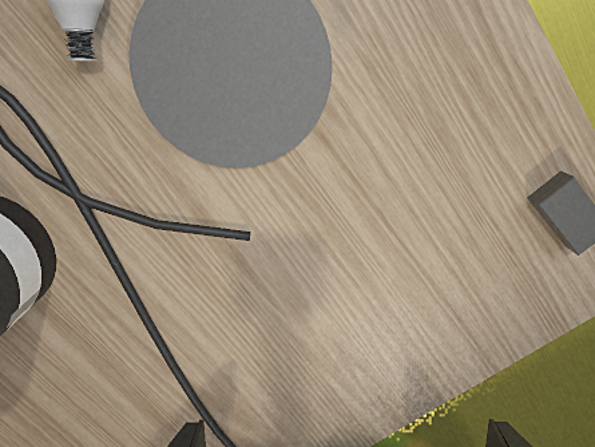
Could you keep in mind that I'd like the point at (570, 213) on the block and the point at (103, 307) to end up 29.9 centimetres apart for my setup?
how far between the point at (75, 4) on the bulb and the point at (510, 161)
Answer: 19.8 centimetres
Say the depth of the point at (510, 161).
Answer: 22.4 centimetres
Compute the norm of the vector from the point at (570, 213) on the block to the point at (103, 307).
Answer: 23.4 centimetres
